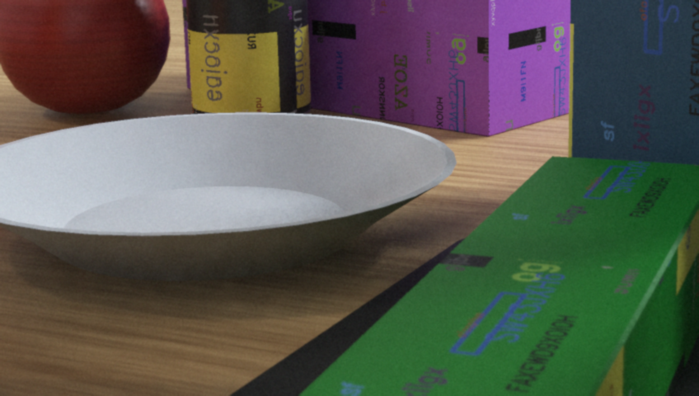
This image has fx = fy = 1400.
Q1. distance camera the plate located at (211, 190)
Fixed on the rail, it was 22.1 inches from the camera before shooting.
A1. 22.1 inches

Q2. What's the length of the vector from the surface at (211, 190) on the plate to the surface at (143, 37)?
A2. 7 inches

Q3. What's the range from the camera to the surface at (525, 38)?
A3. 26.5 inches

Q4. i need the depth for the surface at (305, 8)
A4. 27.4 inches

